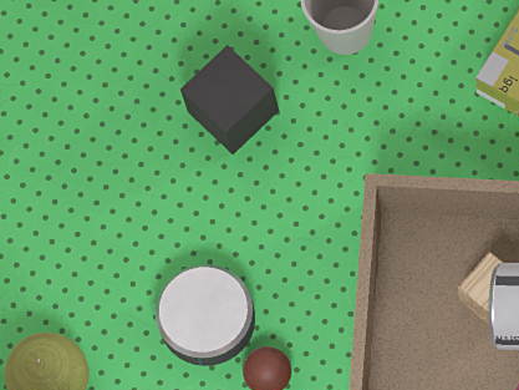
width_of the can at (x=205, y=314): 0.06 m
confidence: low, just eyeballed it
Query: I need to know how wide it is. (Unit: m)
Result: Roughly 0.08 m.
